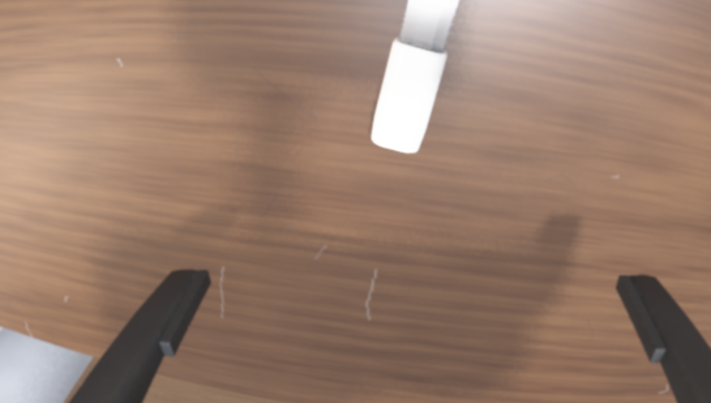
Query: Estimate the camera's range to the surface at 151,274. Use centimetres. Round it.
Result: 18 cm.
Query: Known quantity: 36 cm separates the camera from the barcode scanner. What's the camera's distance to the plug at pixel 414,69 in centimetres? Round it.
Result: 12 cm.
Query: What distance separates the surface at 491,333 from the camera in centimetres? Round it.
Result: 17 cm.
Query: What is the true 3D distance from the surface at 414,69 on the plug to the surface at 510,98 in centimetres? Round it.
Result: 3 cm.
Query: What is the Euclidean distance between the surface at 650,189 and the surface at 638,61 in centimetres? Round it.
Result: 4 cm.
